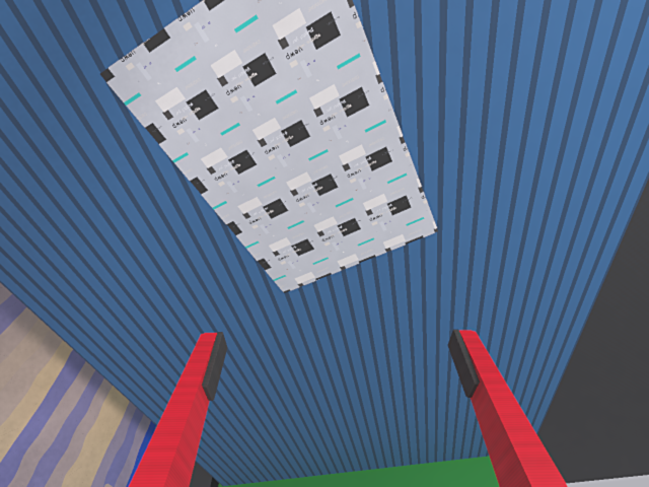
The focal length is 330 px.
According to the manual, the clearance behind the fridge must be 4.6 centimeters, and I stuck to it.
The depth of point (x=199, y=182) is 34 centimeters.
